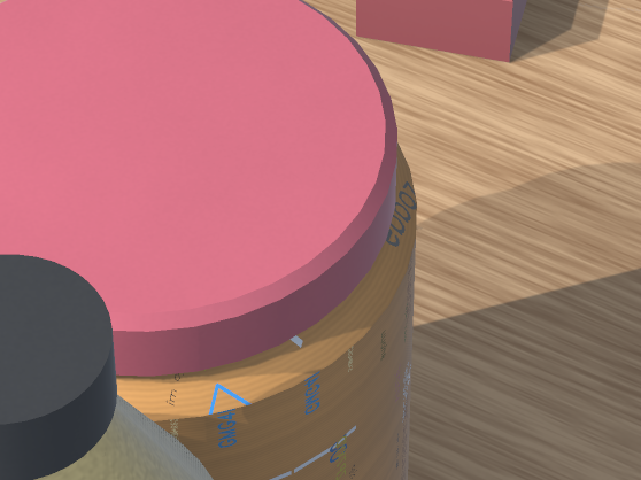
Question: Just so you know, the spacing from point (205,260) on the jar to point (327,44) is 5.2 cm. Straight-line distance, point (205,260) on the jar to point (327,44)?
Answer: 5.2 cm

